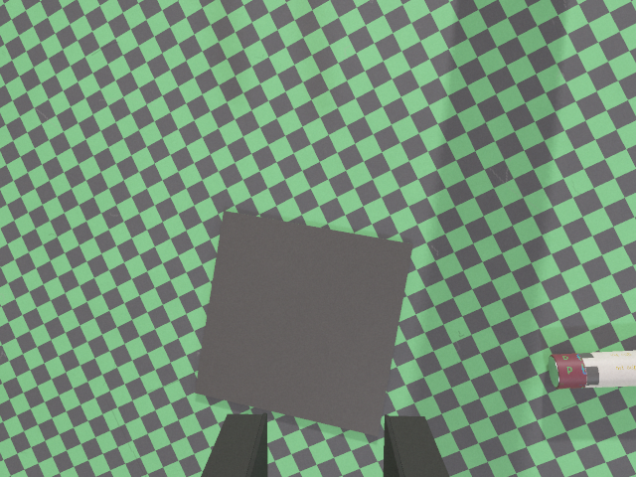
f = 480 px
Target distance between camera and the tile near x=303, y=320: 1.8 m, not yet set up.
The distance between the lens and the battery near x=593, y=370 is 0.2 m.
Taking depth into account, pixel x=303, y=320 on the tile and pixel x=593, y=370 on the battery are 0.12 m apart.
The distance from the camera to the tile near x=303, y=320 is 0.23 m.
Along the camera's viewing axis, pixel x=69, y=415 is 0.25 m out.
